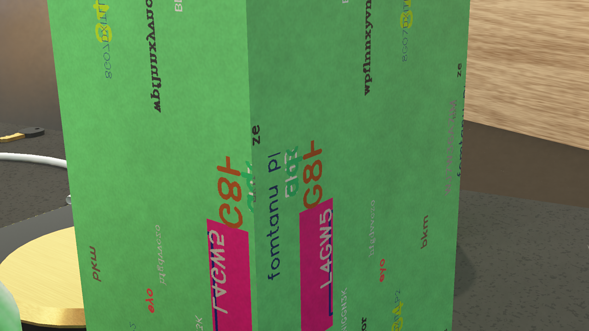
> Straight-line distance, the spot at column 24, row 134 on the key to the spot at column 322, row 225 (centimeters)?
46.3 cm
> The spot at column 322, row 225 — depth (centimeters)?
16.6 cm
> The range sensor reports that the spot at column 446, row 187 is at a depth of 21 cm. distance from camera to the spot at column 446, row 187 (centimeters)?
21 cm
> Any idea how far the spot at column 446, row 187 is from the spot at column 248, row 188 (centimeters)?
8.5 cm
